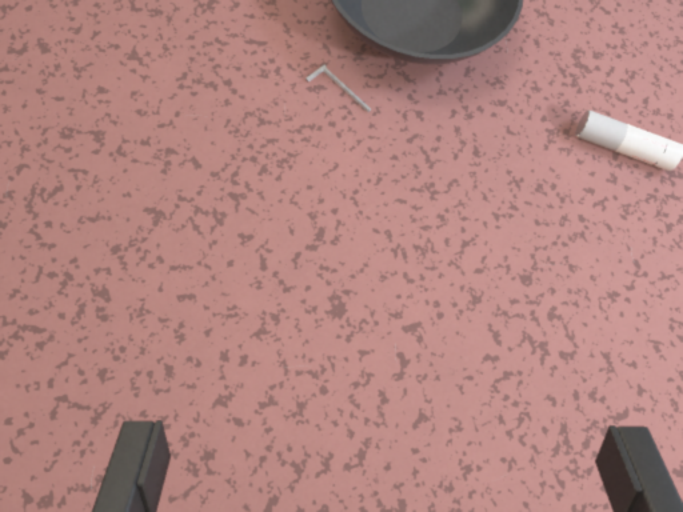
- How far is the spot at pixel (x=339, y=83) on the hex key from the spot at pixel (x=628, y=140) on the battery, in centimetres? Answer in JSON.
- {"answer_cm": 18.9}
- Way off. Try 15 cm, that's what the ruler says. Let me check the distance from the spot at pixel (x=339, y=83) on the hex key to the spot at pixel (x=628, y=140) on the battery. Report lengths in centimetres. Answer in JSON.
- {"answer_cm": 15}
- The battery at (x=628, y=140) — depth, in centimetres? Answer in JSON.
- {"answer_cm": 32.3}
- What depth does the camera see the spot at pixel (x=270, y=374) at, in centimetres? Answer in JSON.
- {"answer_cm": 26.9}
